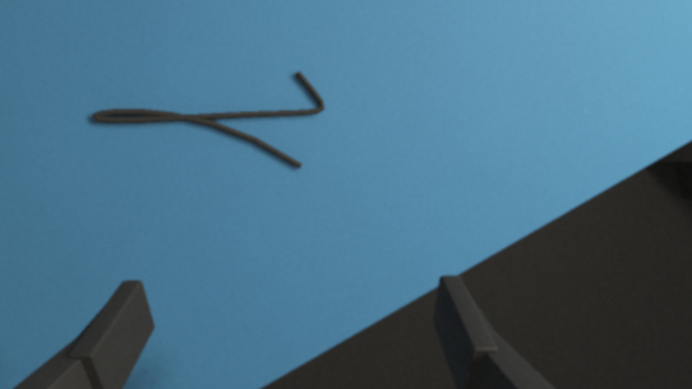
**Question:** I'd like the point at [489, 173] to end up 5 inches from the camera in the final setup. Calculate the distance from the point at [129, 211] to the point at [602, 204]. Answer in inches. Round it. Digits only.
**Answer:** 57

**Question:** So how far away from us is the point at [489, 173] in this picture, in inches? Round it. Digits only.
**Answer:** 10

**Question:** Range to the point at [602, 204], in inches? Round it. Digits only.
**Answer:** 51

